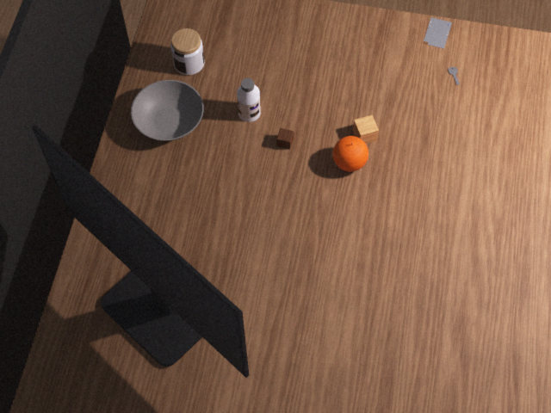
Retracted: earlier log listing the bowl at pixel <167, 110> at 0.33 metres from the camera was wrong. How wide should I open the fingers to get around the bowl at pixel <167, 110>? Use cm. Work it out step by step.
Distance ≈ 225.5 cm
Edges: (143, 133), (190, 86)
Apparent span = √((190 − 143)² + (133 − 86)²) = 66 px
Focal length ≈ 960 px
Real span = distance × apparent span ÷ focal length = 225.5 × 66 ÷ 960 = 15.5 cm
